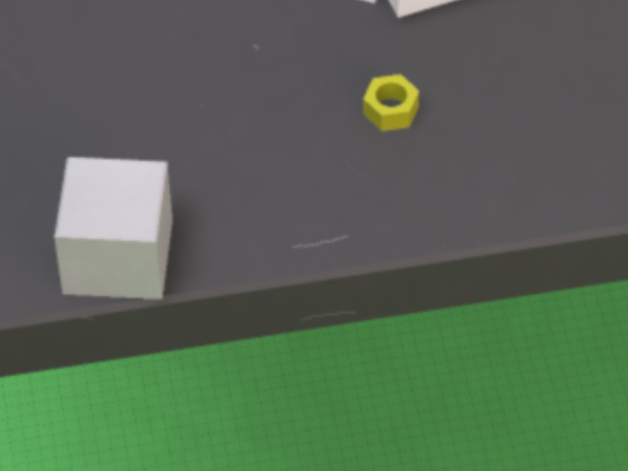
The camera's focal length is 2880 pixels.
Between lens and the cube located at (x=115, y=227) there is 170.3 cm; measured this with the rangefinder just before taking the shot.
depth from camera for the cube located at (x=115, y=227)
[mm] 1703
